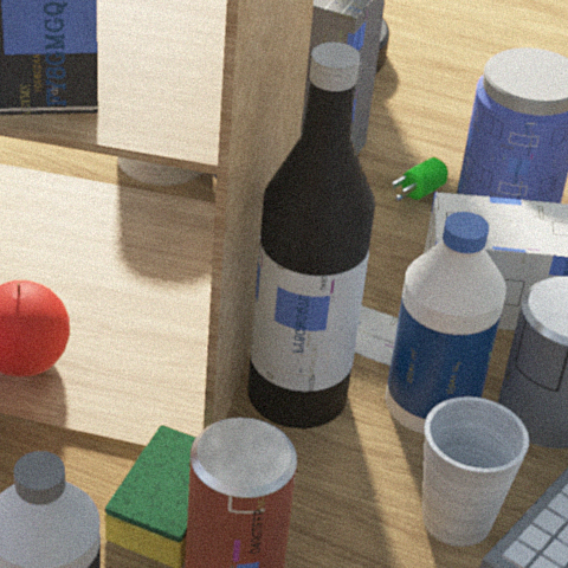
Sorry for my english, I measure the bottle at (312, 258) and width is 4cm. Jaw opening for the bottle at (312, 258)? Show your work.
Real size: about 4.0 cm (given)
There's nothing to calculate: the width is 4.0 cm.
